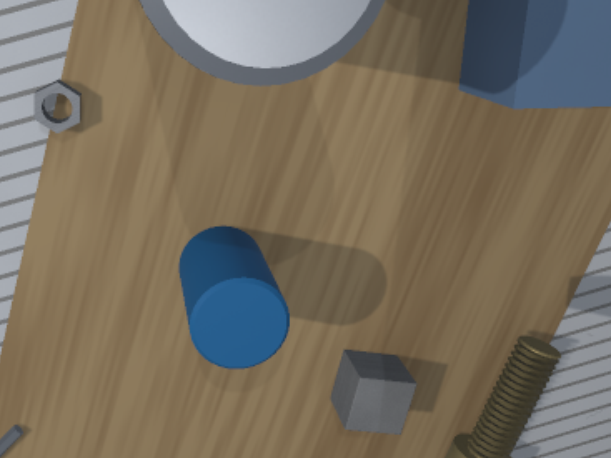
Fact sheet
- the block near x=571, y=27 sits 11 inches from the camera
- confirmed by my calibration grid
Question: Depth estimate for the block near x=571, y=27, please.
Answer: 11 inches

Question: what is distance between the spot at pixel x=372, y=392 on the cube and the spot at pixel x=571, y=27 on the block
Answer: 7 inches

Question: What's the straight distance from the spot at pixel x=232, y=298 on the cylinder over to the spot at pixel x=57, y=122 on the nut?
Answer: 4 inches

